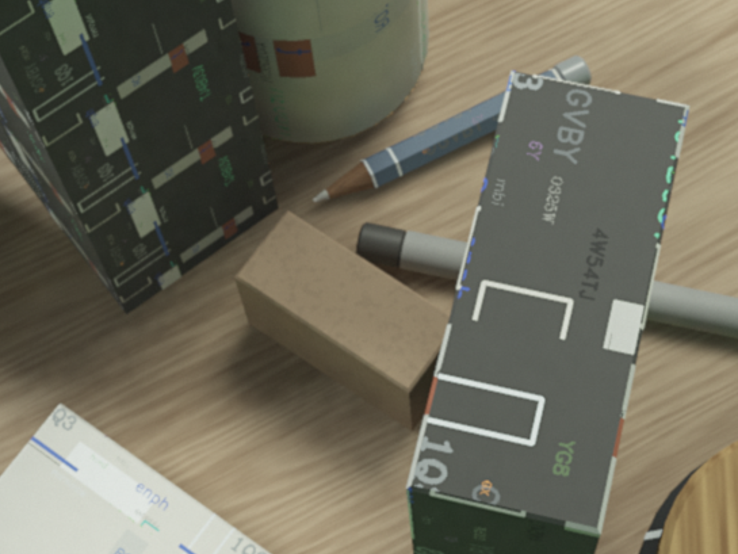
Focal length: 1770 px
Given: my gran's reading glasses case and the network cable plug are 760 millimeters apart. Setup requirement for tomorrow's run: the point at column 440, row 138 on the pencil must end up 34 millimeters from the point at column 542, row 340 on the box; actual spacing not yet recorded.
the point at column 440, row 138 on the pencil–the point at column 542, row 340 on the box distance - 214 millimeters
